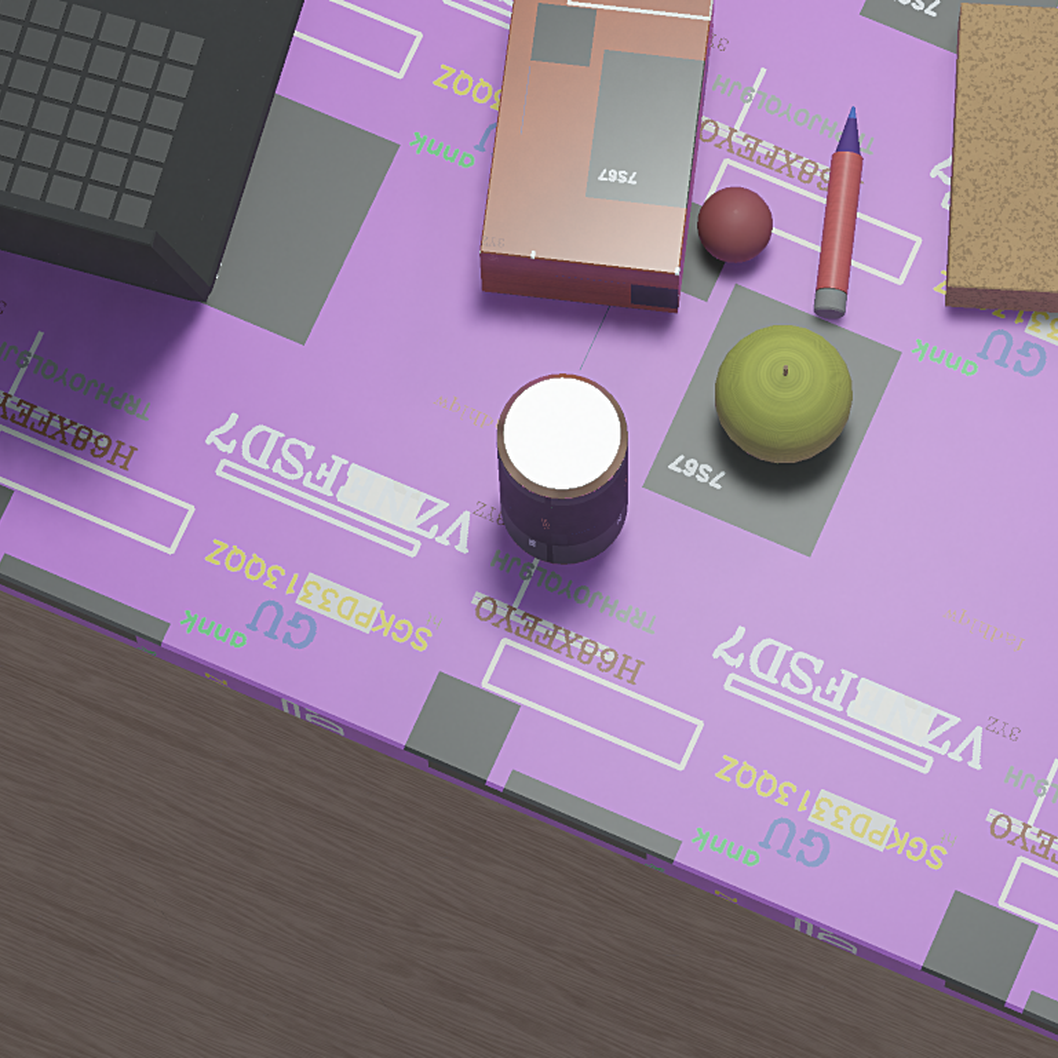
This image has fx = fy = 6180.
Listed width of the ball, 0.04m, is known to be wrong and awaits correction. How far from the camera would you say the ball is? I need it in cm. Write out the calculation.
Physical span ≈ 3.9 cm
Opposite edges: (708, 251), (761, 198)
Apparent span = √((761 − 708)² + (251 − 198)²) = 75 px
Depth = focal length × physical span / apparent span = 6180 × 3.9 / 75 = 321.4 cm
